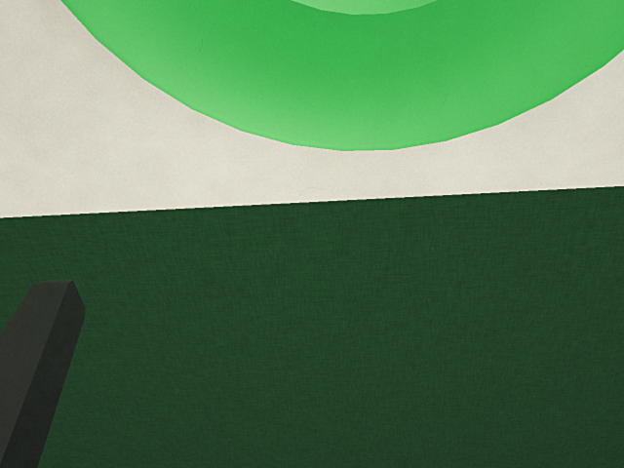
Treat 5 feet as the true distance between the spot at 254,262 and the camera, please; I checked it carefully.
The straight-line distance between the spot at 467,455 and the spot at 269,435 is 2 feet.
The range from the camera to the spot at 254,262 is 5 feet.
